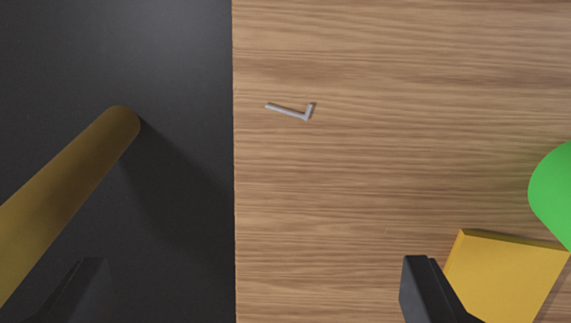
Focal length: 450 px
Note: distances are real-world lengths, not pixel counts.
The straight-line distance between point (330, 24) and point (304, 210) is 15.7 centimeters.
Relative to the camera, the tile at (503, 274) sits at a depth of 40.9 centimeters.
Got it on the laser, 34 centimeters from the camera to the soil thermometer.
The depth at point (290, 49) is 33.2 centimeters.
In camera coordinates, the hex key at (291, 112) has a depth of 35 centimeters.
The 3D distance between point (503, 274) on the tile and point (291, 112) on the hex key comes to 24.5 centimeters.
